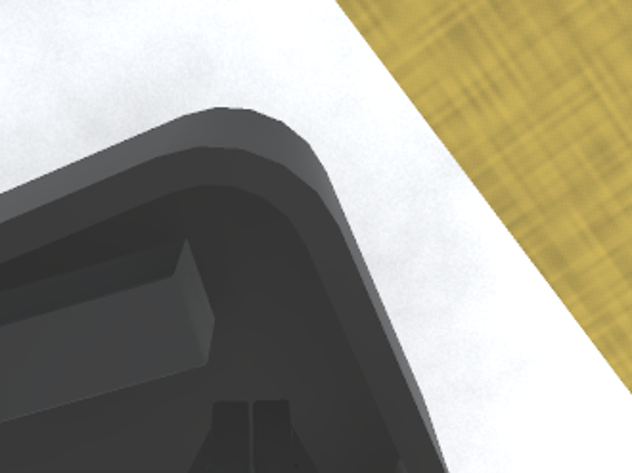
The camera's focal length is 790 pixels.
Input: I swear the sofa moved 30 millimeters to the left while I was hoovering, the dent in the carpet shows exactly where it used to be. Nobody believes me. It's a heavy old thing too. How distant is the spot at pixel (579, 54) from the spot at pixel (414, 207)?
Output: approximately 56 millimeters
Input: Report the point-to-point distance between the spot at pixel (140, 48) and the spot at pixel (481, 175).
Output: approximately 92 millimeters
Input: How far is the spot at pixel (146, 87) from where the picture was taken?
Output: approximately 192 millimeters
